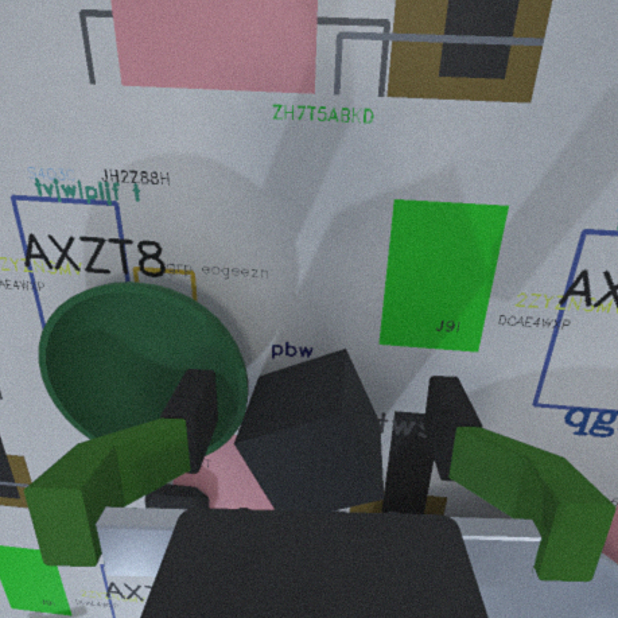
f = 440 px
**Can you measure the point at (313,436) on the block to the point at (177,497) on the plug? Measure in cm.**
10.8 centimeters

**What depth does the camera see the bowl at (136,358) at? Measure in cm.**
19.7 centimeters

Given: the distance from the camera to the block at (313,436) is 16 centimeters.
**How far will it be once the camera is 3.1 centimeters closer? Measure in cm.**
12.9 centimeters

